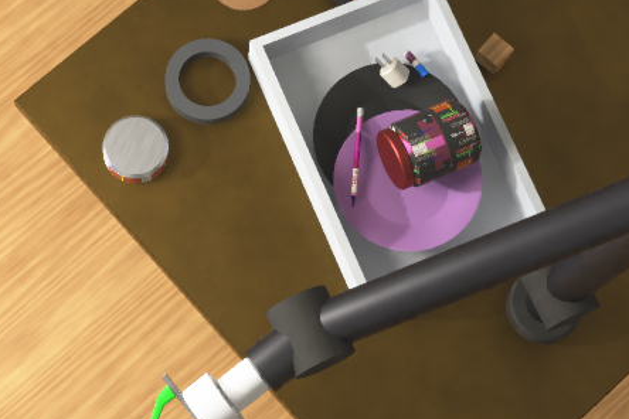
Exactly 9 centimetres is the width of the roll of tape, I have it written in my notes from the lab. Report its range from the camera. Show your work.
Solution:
Actual size = 9.0 cm (given)
Endpoints: (166, 81), (250, 81)
Size in the image = 250 - 166 = 84 px
Focal length ≈ 1890 px
Distance from the camera = focal length · actual size / size in the image = 1890 · 9.0 / 84 = 202.5 cm
